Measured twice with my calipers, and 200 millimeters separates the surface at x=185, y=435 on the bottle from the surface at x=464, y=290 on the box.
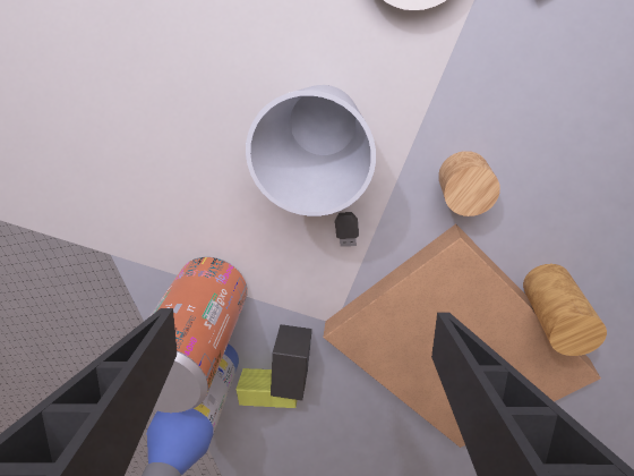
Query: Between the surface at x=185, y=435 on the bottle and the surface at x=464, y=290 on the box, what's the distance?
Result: Between the surface at x=185, y=435 on the bottle and the surface at x=464, y=290 on the box, the distance is 200 millimeters.
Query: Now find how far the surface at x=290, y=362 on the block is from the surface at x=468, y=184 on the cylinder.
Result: A string stretched from the surface at x=468, y=184 on the cylinder to the surface at x=290, y=362 on the block would measure 172 millimeters.
